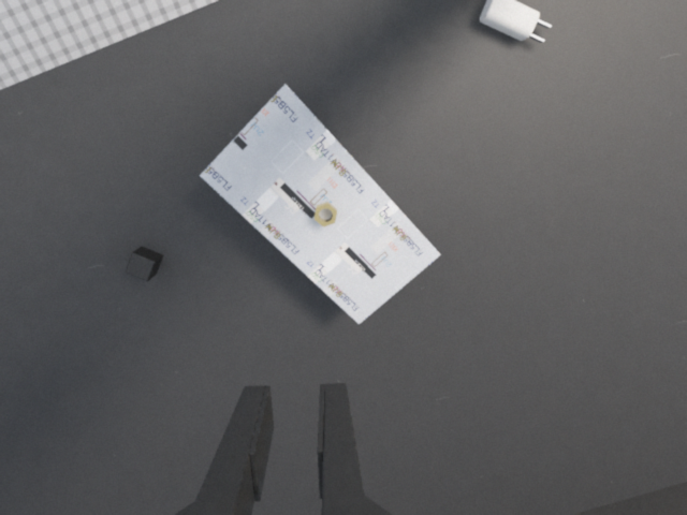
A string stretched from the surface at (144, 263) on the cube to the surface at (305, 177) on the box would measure 0.201 meters.
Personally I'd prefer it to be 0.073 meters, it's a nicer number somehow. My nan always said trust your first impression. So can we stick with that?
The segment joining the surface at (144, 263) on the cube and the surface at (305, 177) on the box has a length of 0.201 meters.
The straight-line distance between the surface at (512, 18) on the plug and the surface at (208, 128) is 0.304 meters.
